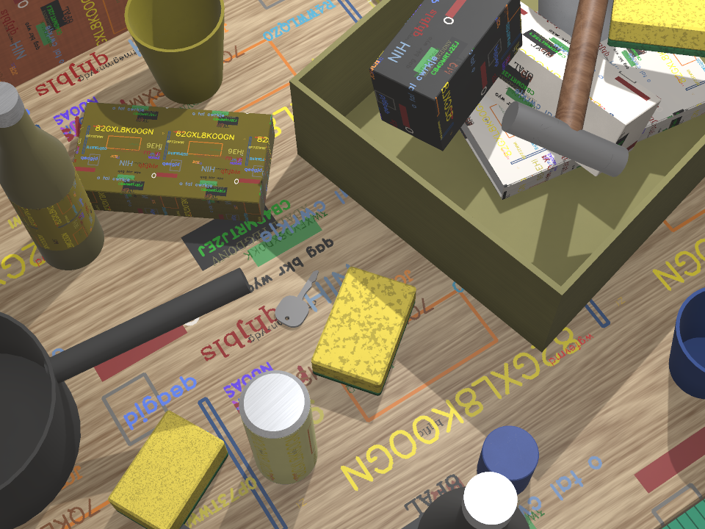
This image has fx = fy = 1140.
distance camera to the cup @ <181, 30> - 112 cm
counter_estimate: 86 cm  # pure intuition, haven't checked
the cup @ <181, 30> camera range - 112 cm
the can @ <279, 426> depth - 83 cm
